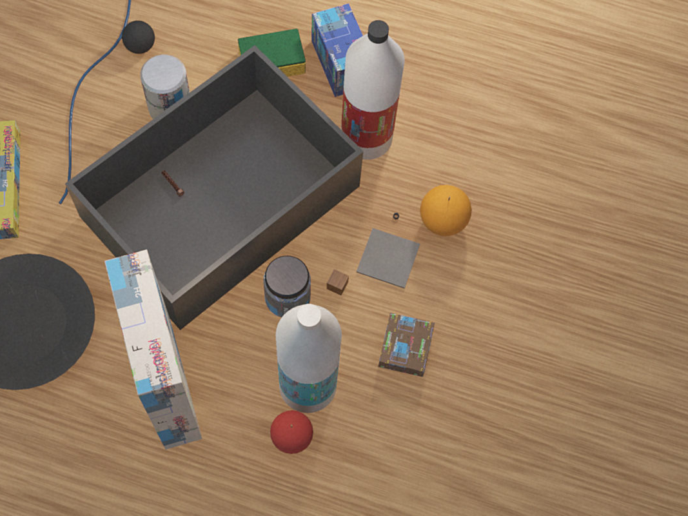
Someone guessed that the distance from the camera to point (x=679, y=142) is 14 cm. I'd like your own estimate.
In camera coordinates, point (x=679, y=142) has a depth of 185 cm.
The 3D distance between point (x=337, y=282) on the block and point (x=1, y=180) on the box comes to 57 cm.
